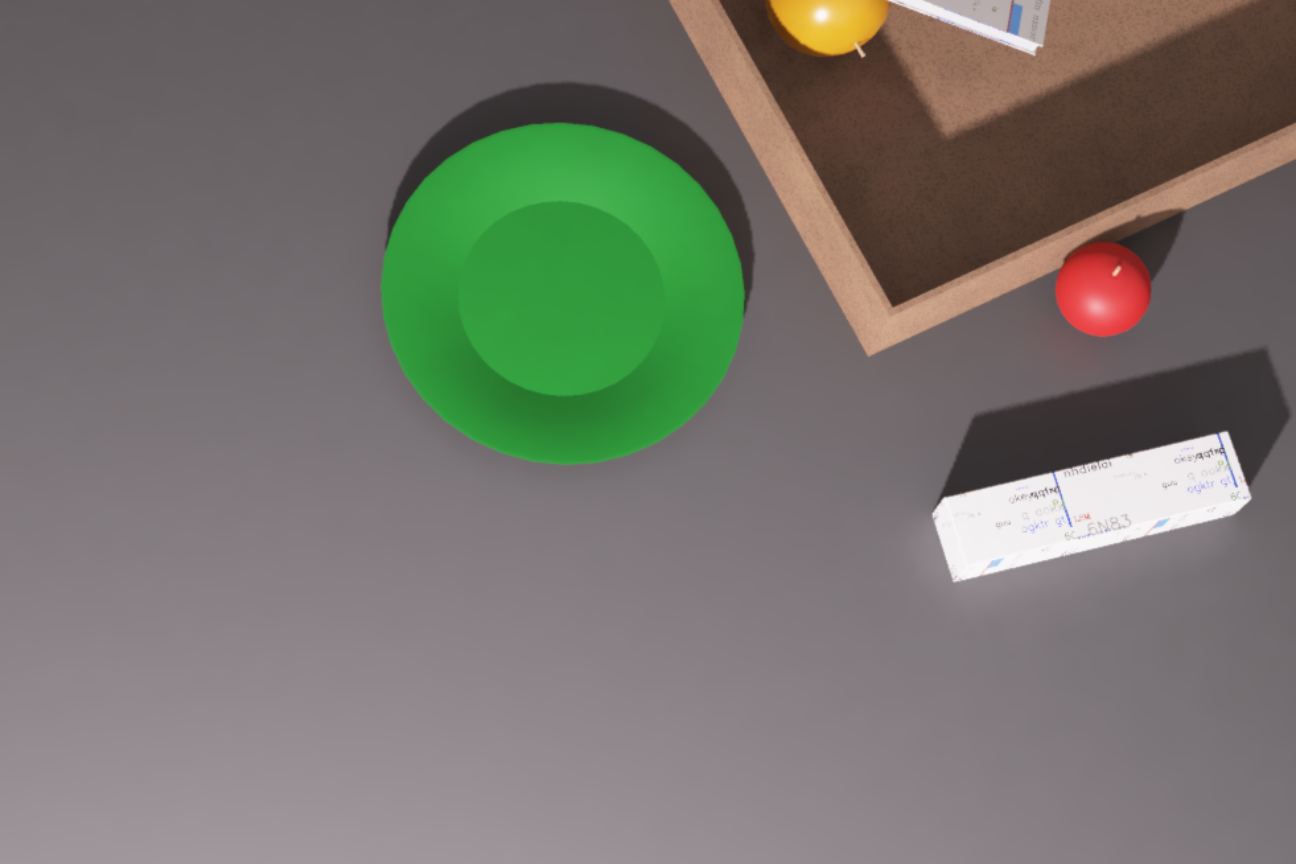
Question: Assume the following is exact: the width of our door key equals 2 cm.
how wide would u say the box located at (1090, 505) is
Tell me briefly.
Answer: I'd say 5 cm.

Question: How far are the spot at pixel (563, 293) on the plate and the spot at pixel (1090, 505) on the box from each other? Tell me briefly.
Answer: About 35 cm.

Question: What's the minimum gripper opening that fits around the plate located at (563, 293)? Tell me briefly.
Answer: Maybe 23 cm.

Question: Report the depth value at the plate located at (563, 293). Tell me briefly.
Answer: 181 cm from the camera.

